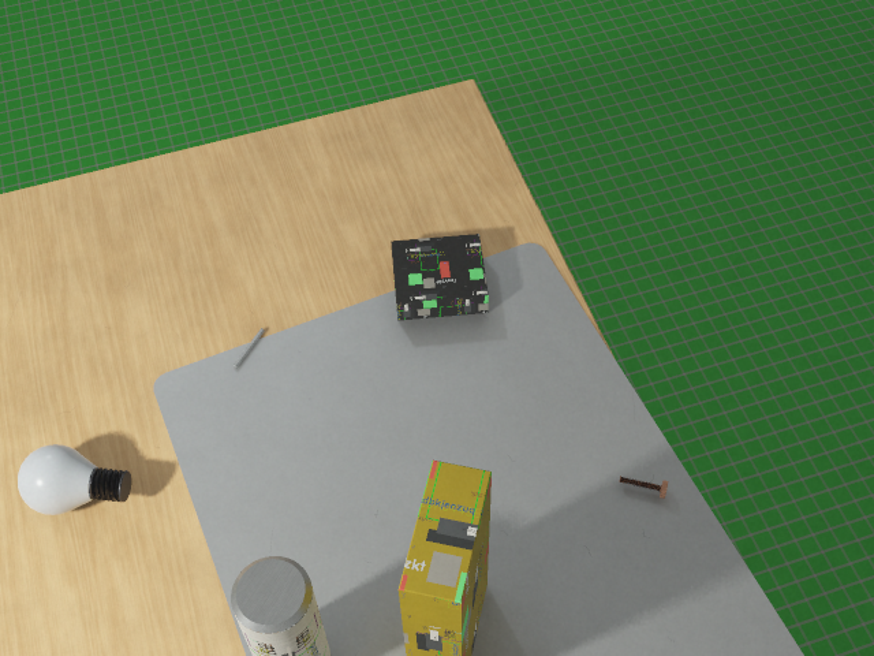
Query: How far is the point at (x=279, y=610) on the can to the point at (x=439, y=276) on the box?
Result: approx. 38 cm
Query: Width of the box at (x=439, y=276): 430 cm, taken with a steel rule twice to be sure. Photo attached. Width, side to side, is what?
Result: It looks closer to 7.9 cm, so I'd double-check that 430 cm.
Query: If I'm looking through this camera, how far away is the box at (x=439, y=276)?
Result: approx. 102.4 cm
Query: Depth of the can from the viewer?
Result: approx. 73.7 cm
